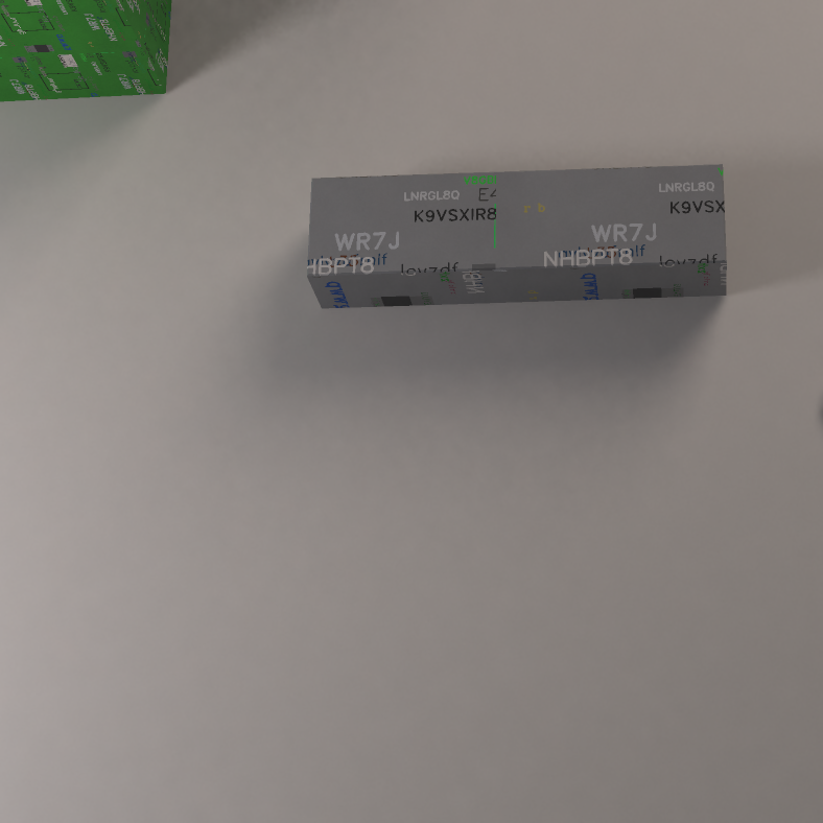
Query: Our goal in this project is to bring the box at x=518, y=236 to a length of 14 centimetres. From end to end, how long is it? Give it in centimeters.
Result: 18.9 centimetres
